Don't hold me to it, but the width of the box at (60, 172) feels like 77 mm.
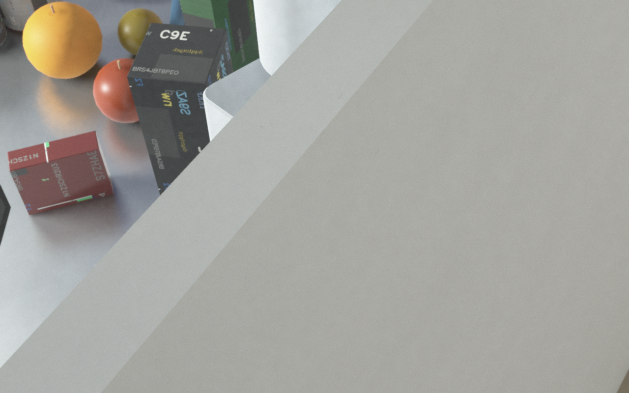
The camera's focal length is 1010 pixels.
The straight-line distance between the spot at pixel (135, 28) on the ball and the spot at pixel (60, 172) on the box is 212 mm.
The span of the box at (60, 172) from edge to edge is 87 mm.
